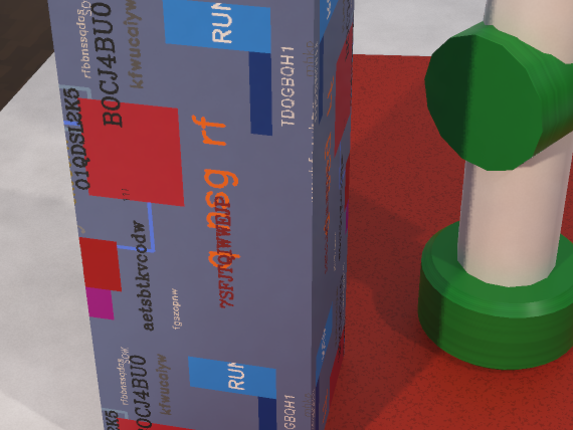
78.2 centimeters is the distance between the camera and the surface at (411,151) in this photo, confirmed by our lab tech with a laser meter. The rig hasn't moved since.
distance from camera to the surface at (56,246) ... 70.4 centimeters
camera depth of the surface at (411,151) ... 78.2 centimeters
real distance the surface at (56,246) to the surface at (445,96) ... 27.3 centimeters
